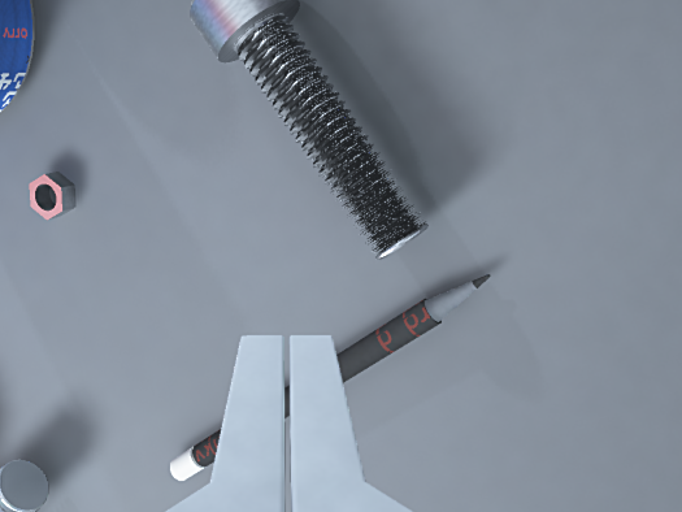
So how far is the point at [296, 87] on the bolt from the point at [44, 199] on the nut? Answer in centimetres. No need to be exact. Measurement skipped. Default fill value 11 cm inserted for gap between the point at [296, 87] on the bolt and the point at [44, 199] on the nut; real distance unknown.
10 cm
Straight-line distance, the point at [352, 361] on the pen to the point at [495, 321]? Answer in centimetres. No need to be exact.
4 cm
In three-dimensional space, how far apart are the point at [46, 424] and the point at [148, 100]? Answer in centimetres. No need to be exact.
13 cm
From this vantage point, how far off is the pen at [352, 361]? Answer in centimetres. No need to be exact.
20 cm
